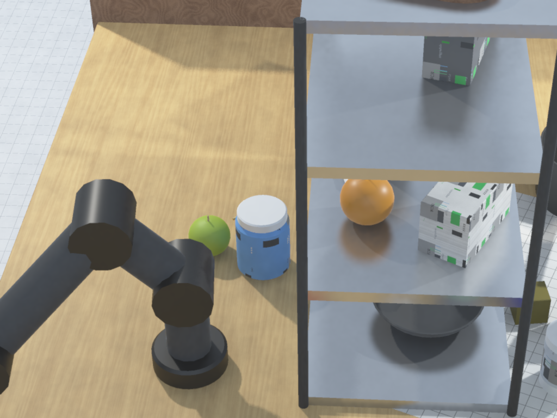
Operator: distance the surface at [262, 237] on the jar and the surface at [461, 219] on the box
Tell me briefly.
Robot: Roughly 0.37 m in a straight line.
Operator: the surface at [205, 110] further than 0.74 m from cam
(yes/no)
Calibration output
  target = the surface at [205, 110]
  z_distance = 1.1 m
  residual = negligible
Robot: yes
